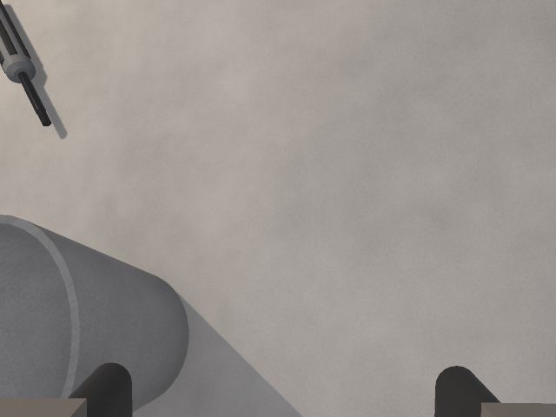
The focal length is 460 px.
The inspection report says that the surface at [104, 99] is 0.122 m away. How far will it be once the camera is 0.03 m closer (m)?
It works out to 0.092 m.
